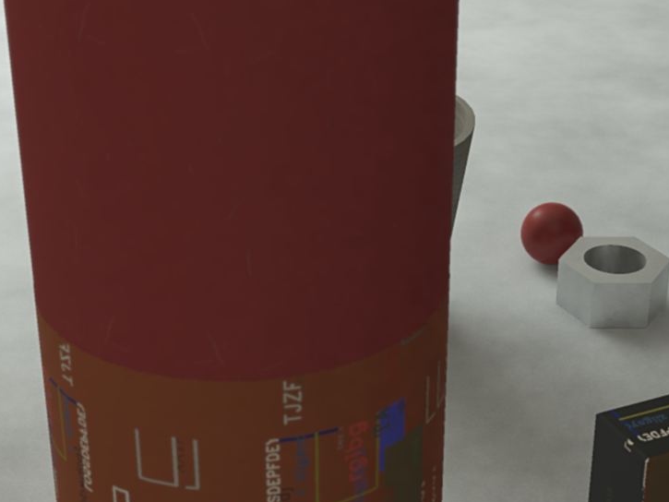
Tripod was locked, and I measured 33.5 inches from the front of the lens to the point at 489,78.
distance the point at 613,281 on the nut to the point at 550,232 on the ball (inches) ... 1.9
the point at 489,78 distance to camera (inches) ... 33.5
